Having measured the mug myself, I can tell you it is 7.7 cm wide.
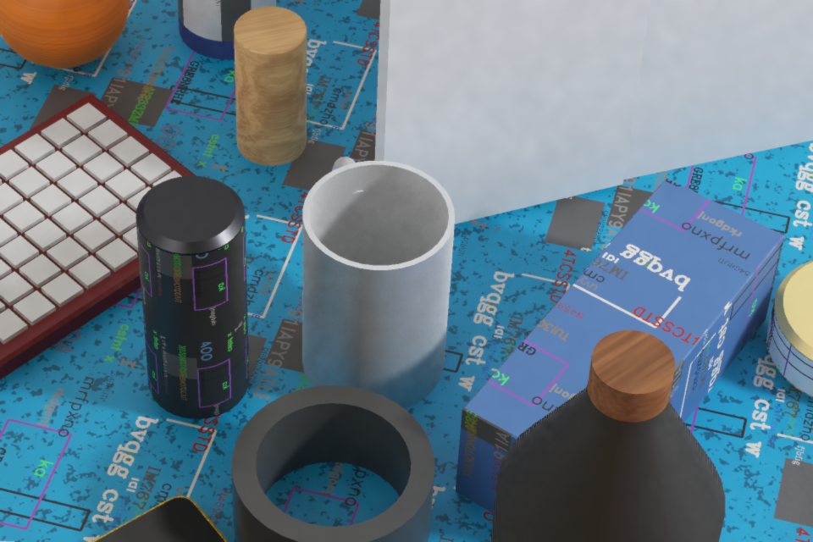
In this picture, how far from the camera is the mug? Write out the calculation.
True size ≈ 7.7 cm, as given
Endpoints: (302, 277), (449, 288)
Size in pixels = √((449 − 302)² + (288 − 277)²) = 147 px
Focal length ≈ 2260 px
Distance = focal length × true size ÷ size in pixels = 2260 × 7.7 ÷ 147 = 118.4 cm
